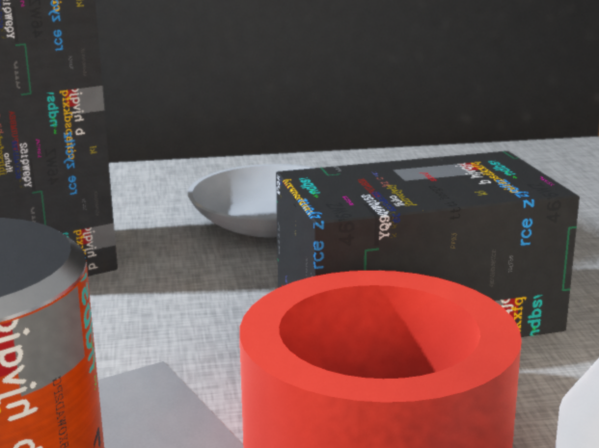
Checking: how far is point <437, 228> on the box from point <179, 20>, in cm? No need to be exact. It comes to 39 centimetres.
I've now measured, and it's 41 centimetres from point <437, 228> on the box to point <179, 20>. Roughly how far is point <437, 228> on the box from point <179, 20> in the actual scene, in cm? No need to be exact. It comes to 41 centimetres.
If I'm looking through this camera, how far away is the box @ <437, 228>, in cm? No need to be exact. Depth: 46 centimetres.
